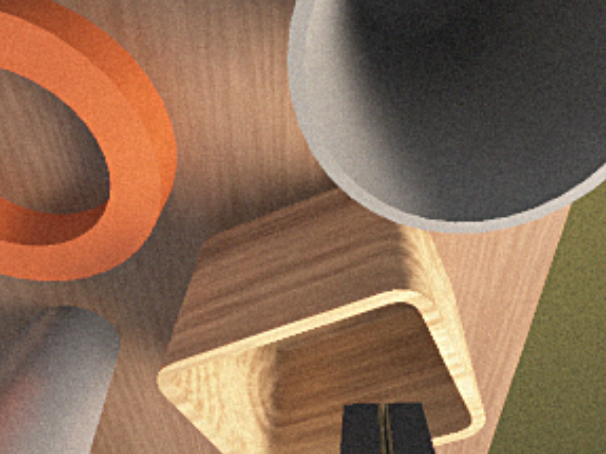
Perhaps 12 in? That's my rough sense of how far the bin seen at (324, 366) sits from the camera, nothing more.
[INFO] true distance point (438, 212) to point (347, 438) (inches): 2.1
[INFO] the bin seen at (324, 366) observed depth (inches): 10.6
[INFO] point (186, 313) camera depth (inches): 8.4
